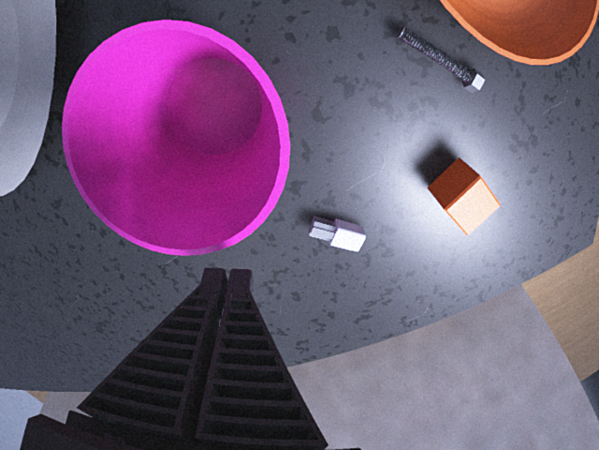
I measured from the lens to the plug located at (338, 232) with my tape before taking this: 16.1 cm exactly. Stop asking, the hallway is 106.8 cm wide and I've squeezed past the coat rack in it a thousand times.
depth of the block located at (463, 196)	13.3 cm.
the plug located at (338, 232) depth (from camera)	16.1 cm.
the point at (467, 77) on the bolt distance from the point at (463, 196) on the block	5.8 cm.
